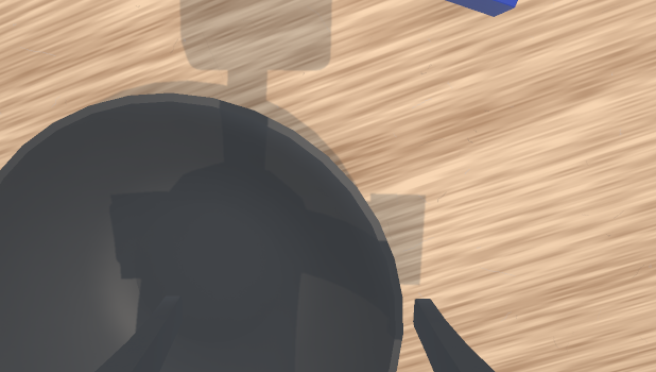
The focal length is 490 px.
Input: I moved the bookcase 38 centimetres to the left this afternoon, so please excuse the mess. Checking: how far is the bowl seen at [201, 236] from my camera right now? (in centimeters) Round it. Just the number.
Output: 23
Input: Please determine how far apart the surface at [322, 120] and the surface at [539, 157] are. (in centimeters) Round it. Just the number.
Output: 10
